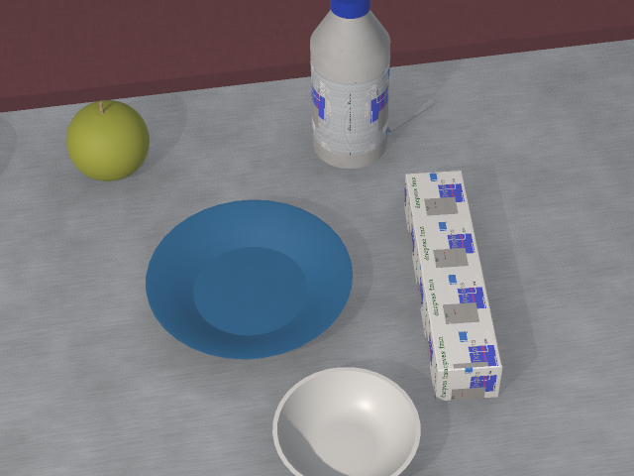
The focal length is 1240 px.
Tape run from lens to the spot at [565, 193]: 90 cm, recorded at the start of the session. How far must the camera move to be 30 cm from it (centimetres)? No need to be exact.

60 cm

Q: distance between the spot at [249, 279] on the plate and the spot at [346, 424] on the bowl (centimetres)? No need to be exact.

13 cm

